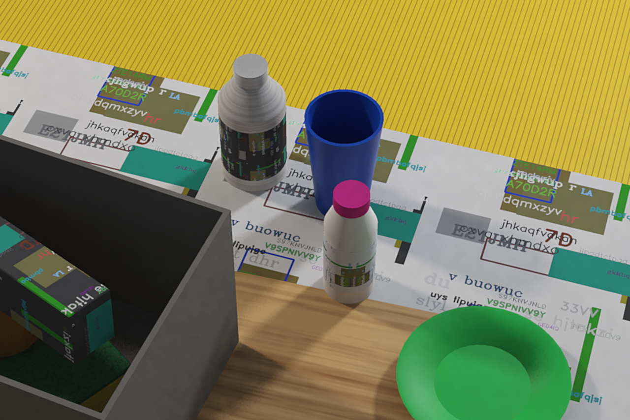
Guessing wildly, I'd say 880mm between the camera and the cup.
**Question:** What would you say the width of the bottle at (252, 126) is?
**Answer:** Close to 59mm.

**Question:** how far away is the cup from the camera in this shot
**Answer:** It's about 1287mm away.

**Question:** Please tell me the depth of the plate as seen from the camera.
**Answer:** About 1198mm from the camera.

